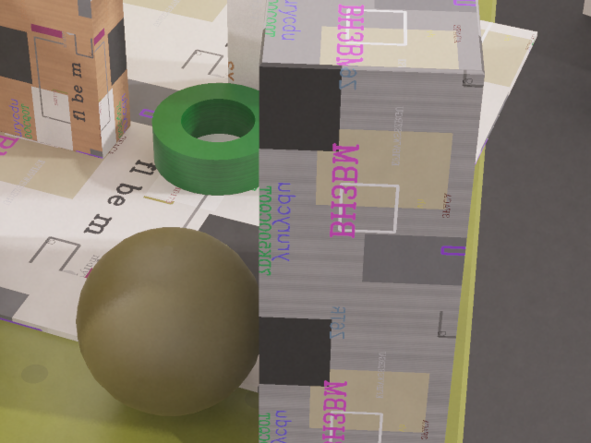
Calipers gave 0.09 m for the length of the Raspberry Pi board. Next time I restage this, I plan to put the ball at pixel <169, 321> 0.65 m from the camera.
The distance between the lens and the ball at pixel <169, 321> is 0.52 m.
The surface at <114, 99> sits 0.68 m from the camera.
